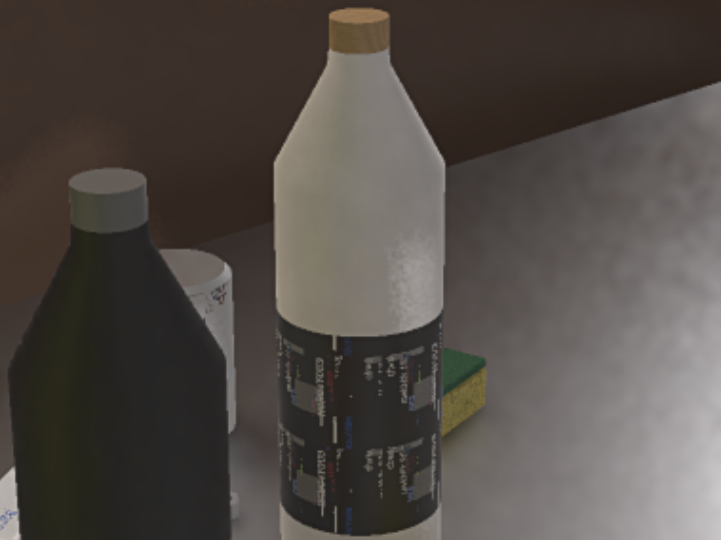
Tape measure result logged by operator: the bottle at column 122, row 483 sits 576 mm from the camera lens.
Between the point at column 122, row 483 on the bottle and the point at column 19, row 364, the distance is 46 mm.
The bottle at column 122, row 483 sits 576 mm from the camera.
